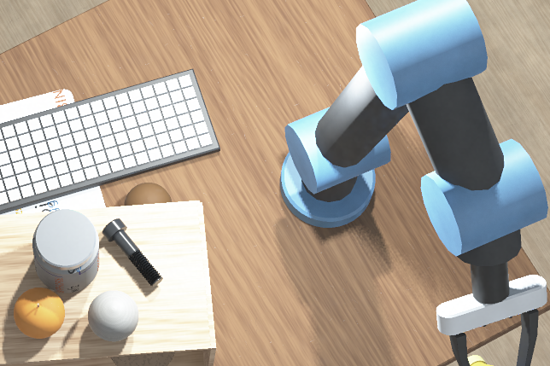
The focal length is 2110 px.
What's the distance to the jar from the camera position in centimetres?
269

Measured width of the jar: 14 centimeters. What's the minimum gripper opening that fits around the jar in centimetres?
14

